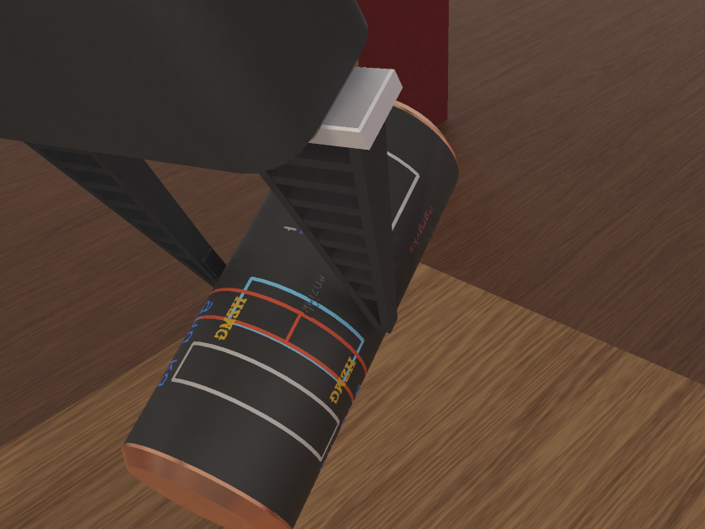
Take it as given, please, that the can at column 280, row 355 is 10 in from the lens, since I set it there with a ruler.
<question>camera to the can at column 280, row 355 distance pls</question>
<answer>I'll go with the given 10 in.</answer>
